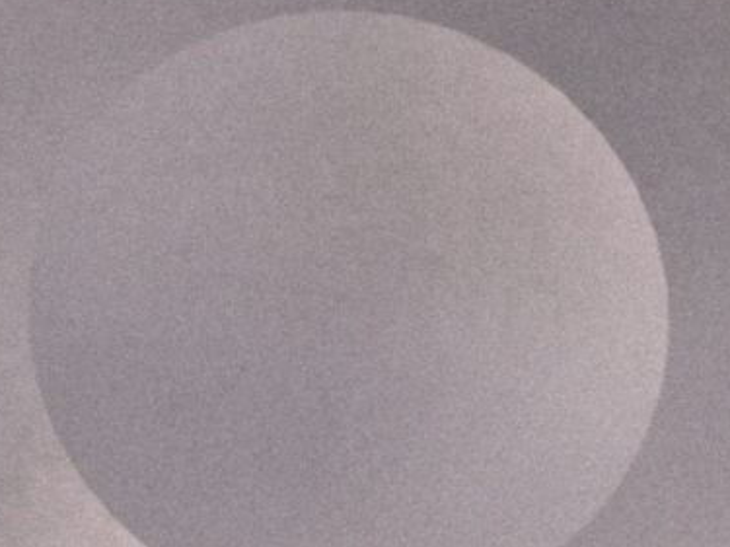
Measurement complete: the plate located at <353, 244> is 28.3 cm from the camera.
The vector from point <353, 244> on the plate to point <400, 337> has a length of 2.6 cm.
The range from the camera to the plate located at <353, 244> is 28.3 cm.
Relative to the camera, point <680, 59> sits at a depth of 25.7 cm.
